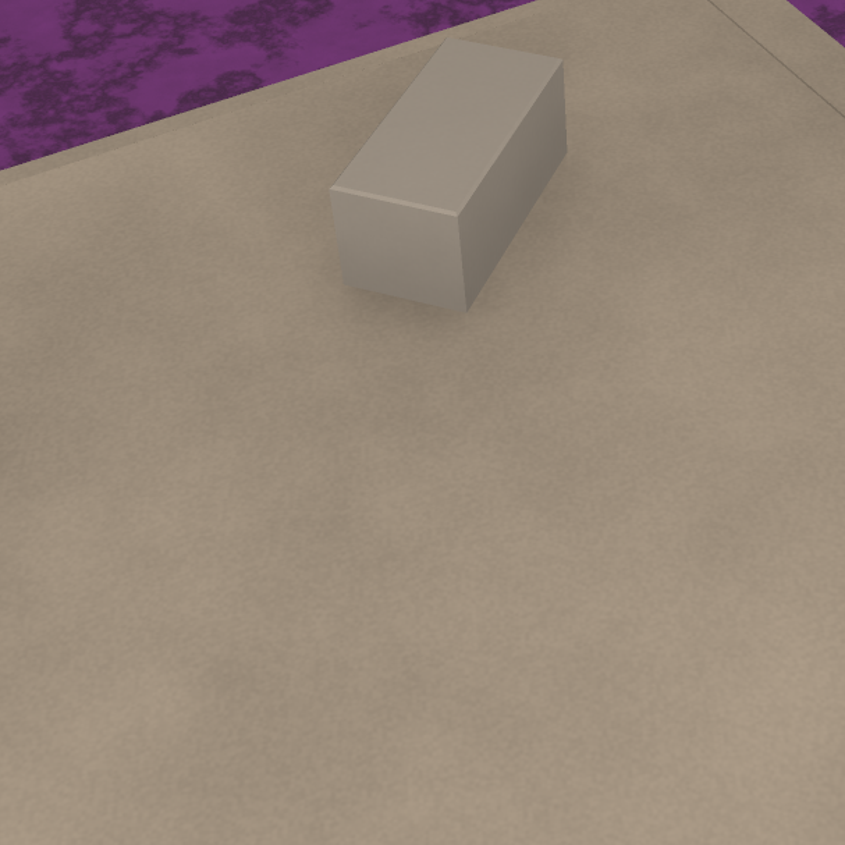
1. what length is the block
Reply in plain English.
Along its longest axis, the block measures 4 centimeters.
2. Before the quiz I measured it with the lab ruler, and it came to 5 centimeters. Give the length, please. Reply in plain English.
The longest visible dimension of the block is 5 centimeters.
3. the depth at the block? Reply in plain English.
In camera coordinates, the block has a depth of 29 centimeters.
